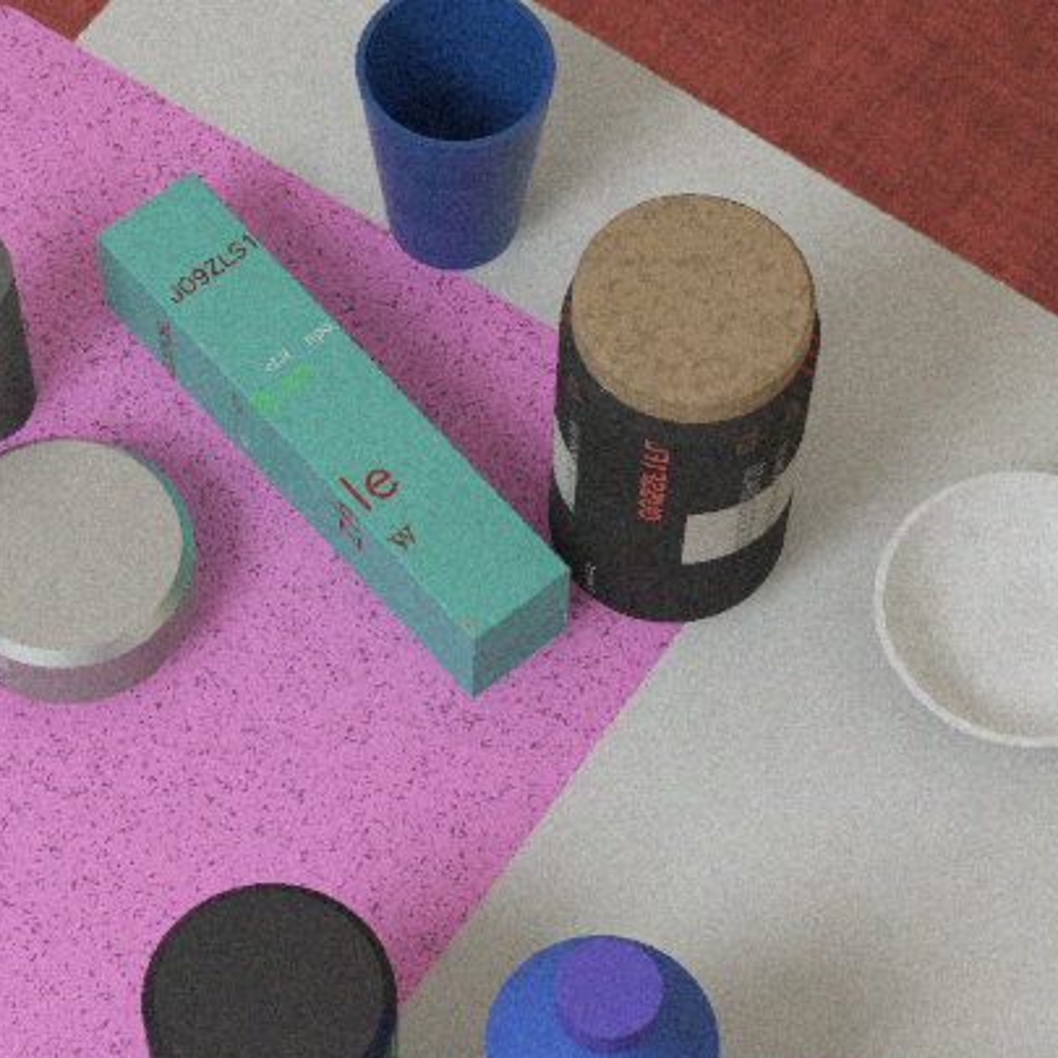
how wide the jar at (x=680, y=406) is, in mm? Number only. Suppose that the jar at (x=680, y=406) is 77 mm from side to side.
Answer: 77
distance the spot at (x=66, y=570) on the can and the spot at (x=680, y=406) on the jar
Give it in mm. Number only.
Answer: 218
